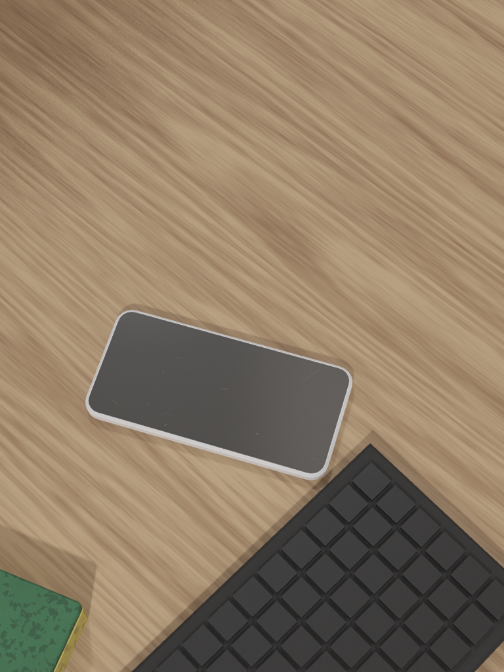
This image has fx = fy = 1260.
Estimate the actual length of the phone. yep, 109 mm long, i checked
109 mm.
